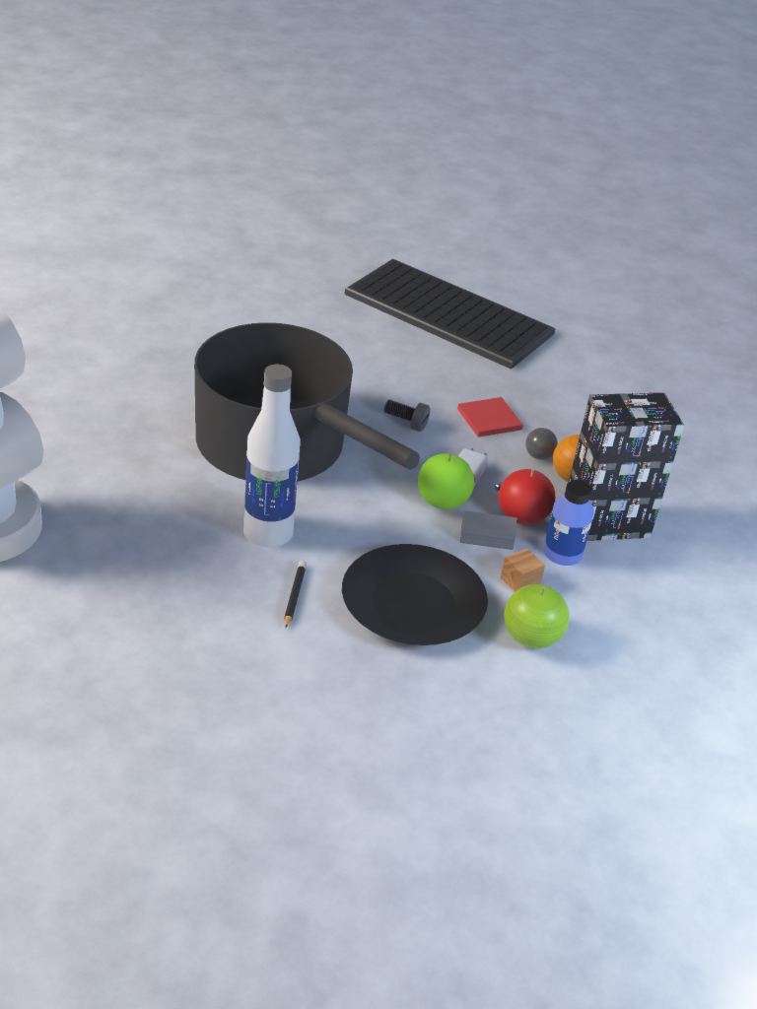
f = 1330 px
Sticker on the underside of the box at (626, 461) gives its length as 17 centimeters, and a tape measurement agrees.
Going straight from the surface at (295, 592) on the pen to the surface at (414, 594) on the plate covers 12 centimeters.
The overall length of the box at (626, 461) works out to 17 centimeters.
